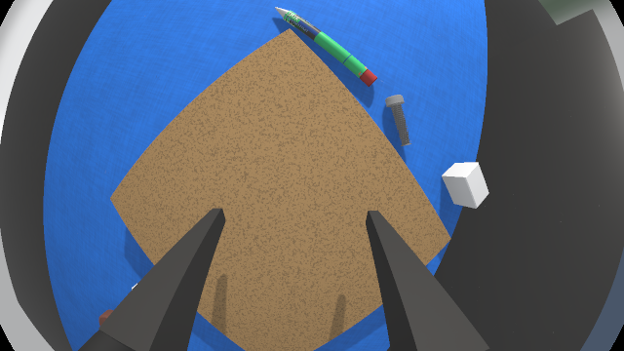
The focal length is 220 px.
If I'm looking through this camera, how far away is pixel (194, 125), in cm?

Relative to the camera, pixel (194, 125) sits at a depth of 15.4 cm.

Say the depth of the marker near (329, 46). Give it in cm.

The marker near (329, 46) has a depth from the camera of 18.5 cm.

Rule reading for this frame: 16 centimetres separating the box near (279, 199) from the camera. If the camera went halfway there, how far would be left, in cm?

That would be 8 cm.

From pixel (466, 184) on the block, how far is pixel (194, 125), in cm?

In the real scene, pixel (466, 184) on the block and pixel (194, 125) are separated by 25.1 cm, point to point.

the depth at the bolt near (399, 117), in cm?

The range from the camera to the bolt near (399, 117) is 19 cm.

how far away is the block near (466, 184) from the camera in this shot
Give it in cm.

The depth at the block near (466, 184) is 17.3 cm.

